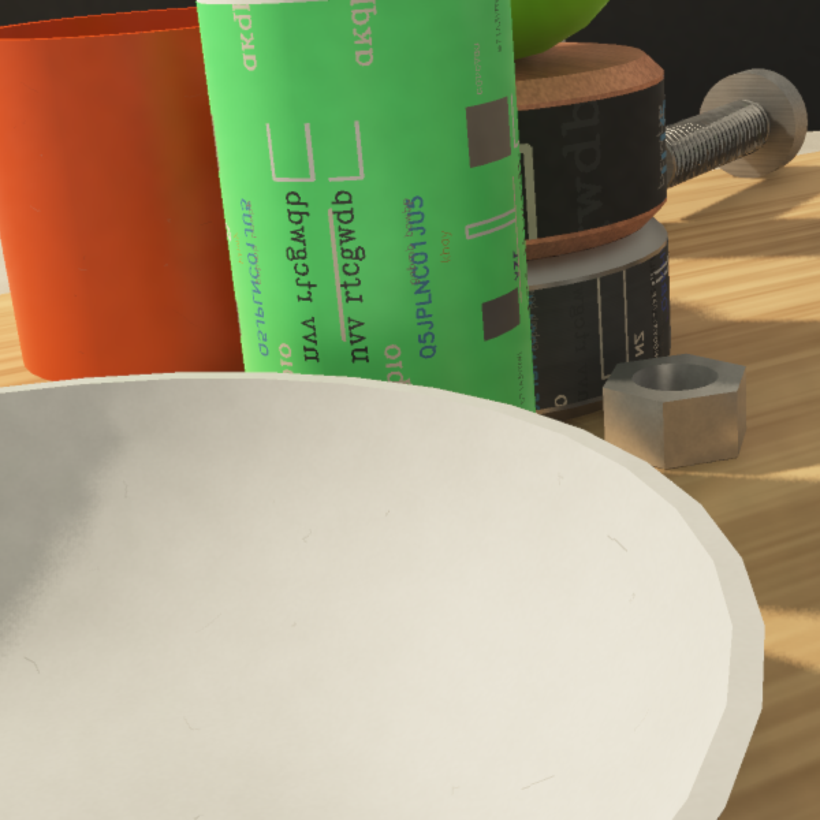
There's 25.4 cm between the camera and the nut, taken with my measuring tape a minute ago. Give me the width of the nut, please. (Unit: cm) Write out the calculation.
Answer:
Depth ≈ 25.4 cm (given)
Edge pixels: (604, 412), (745, 412)
Apparent size = 745 - 604 = 141 px
Focal length ≈ 1440 px
True size = depth × apparent size / focal length = 25.4 × 141 / 1440 = 2.5 cm
